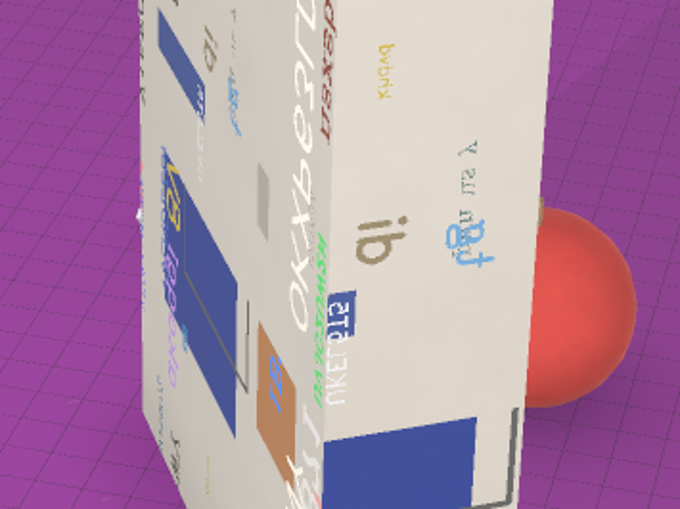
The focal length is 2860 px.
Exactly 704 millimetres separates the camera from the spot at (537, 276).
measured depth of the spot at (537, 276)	704 millimetres
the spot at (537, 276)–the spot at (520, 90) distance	174 millimetres
